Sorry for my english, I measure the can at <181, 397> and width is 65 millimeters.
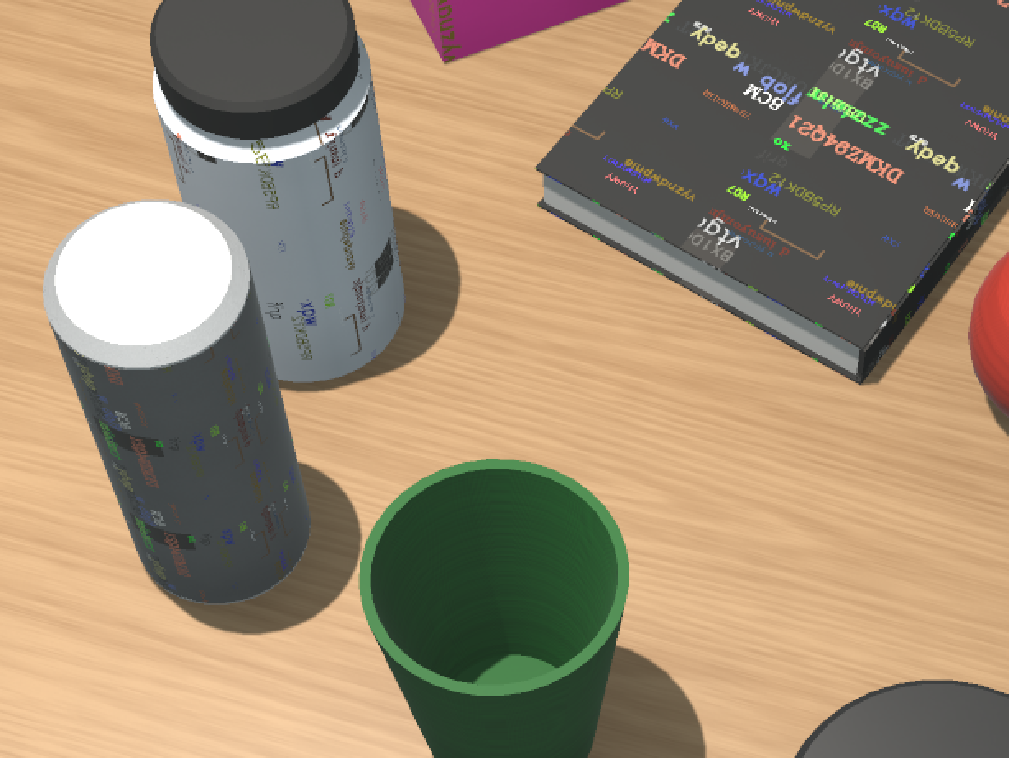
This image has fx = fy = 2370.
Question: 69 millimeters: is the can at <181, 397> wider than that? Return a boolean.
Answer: false

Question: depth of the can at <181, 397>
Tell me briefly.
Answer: The depth is 777 millimeters.

